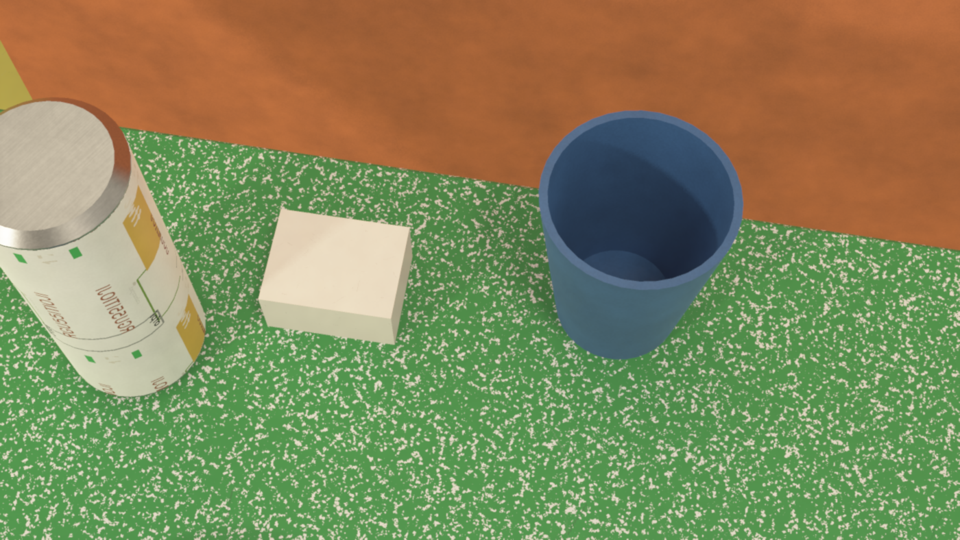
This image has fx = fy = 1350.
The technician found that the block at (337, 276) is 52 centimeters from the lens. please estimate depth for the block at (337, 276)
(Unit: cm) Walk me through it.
Distance ≈ 52.0 cm (your figure)
Answer: 52.0 cm
